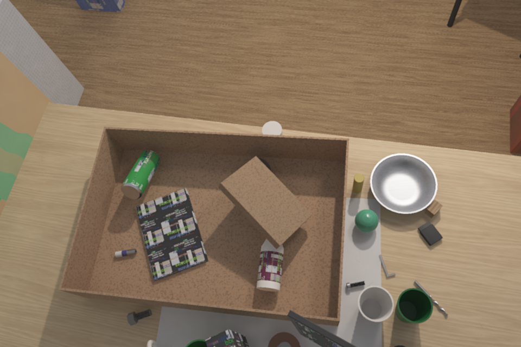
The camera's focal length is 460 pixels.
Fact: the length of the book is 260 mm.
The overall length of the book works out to 260 mm.
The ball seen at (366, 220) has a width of 70 mm.
